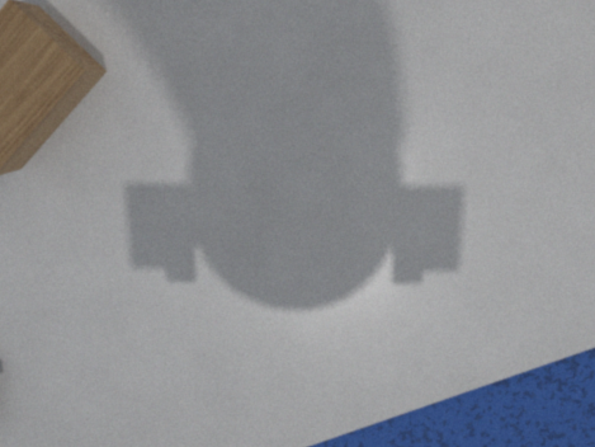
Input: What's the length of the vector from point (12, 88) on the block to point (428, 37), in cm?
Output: 13.8
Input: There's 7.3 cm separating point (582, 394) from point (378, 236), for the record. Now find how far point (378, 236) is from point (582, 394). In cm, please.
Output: 7.3
